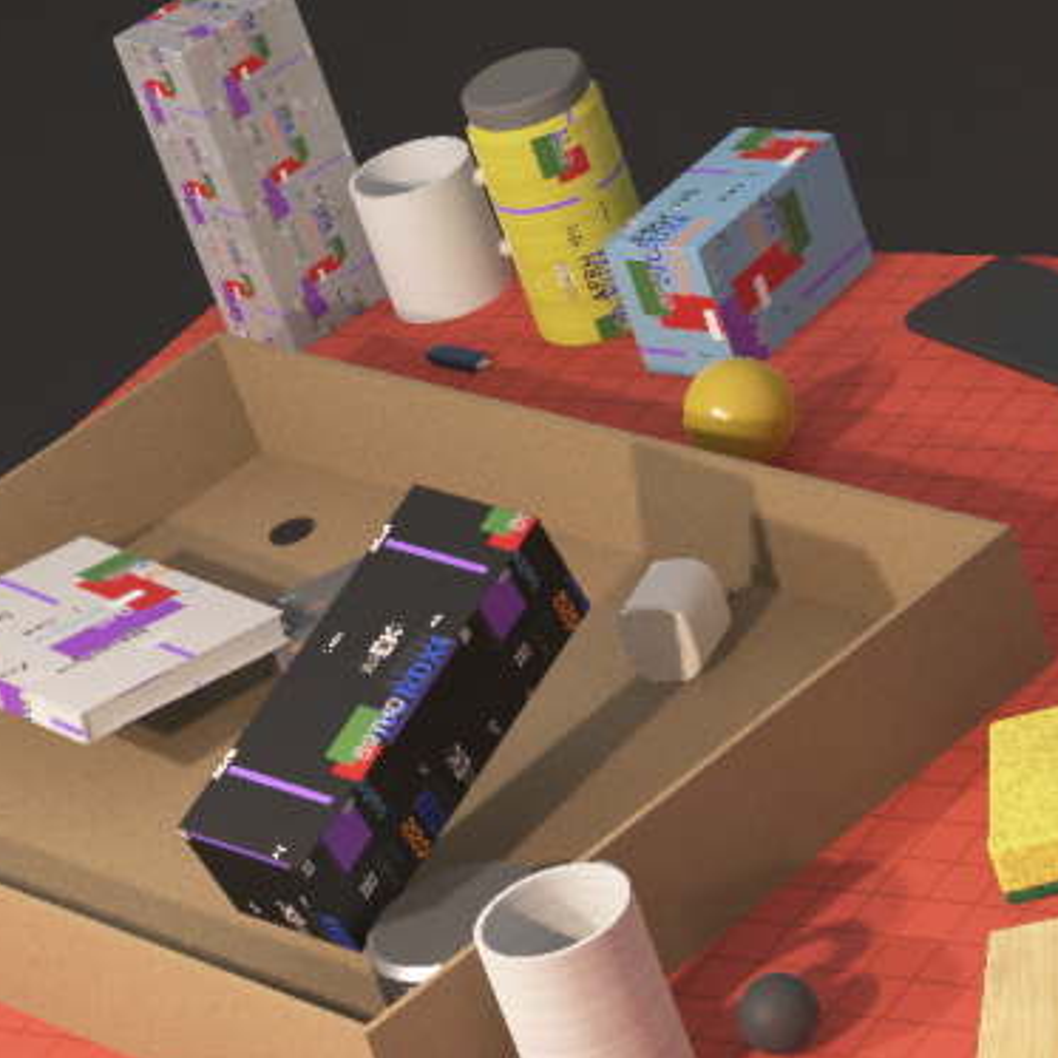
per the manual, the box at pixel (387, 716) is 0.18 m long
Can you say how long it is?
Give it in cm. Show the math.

Real size ≈ 18.0 cm (as stated)
No estimate is needed, so the answer is 18.0 cm.
